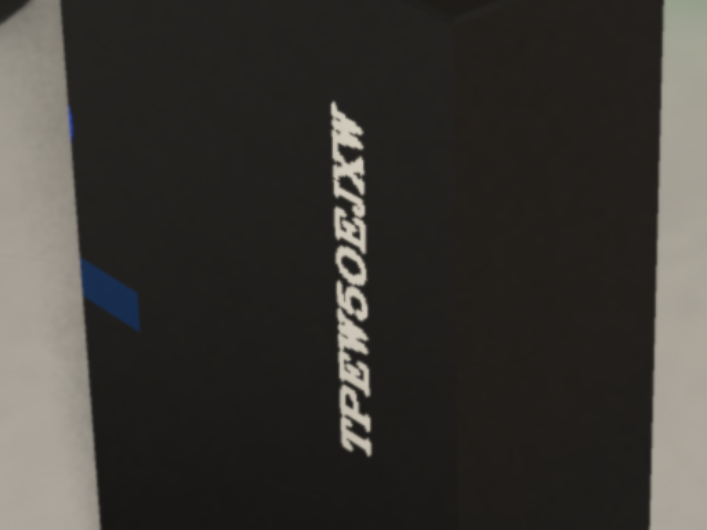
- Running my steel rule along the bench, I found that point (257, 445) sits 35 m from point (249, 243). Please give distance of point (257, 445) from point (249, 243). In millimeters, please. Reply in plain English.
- 35 m can't be right. It looks like about 35mm.
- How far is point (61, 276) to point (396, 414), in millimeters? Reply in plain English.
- About 265mm.
